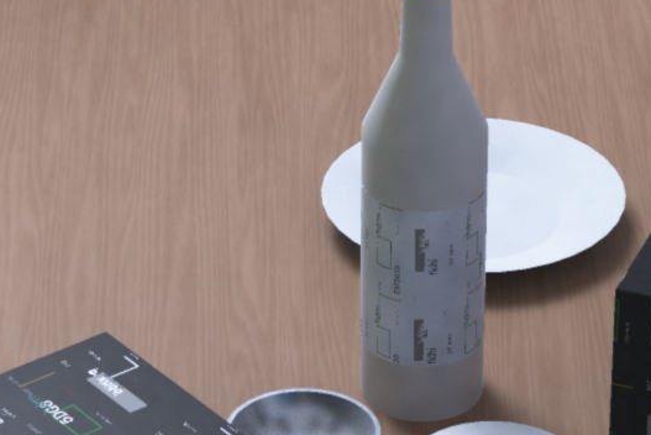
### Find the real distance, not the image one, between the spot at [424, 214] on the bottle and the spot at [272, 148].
0.4 m

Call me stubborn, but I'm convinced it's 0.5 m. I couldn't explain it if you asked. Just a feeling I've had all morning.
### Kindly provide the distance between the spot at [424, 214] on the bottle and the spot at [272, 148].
0.4 m

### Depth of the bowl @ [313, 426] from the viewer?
2.5 m

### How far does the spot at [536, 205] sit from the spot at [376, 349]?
0.3 m

